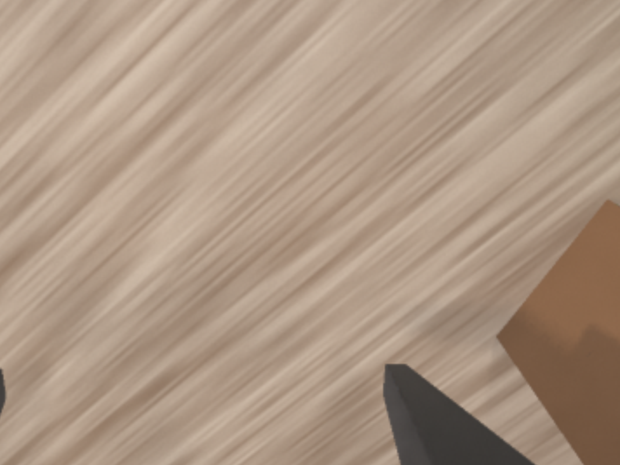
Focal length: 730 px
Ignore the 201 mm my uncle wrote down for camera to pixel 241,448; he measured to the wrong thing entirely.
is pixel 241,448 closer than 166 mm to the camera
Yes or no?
no
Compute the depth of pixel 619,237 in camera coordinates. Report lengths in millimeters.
199 mm
